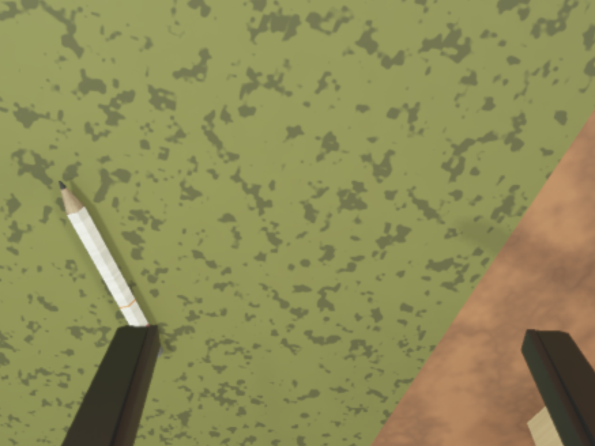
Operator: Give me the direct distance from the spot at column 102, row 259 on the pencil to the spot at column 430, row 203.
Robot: 13.8 cm
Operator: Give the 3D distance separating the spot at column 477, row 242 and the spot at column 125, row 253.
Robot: 15 cm
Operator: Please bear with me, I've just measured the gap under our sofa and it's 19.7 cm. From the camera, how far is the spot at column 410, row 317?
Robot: 27.7 cm
